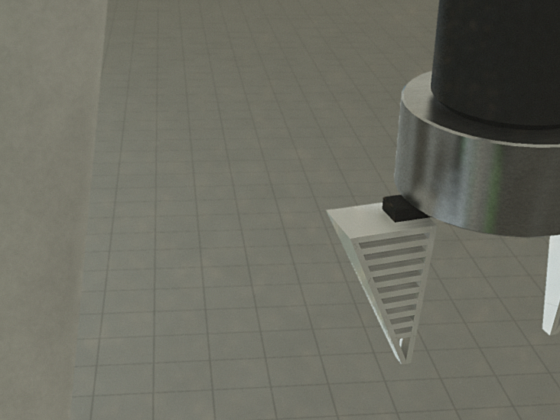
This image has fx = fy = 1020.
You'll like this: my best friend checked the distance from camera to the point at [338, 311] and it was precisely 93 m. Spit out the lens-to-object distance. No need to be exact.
I think there's been a mix-up: it looks like 93 centimeters, not 93 m.
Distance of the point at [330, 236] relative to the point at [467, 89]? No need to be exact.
73 centimeters
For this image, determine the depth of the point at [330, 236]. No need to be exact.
109 centimeters
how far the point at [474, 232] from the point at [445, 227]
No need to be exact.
3 centimeters
